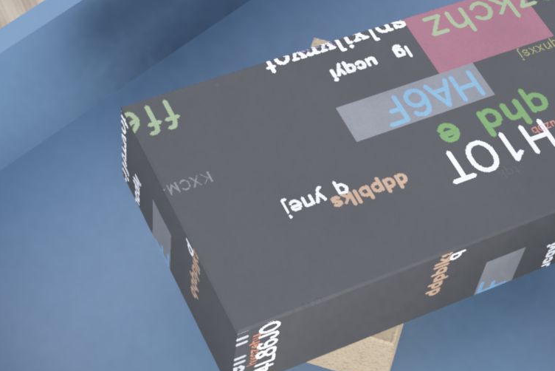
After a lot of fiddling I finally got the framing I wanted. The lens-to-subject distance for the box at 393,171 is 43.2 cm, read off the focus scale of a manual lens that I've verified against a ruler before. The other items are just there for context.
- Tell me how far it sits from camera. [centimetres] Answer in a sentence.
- The depth of the box at 393,171 is 43.2 centimeters.
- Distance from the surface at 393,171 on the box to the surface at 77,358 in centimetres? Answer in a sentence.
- The Euclidean distance from the surface at 393,171 on the box to the surface at 77,358 measures 15.4 centimeters.
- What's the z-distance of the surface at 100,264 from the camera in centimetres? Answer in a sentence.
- The camera is separated from the surface at 100,264 by 52.5 centimeters.
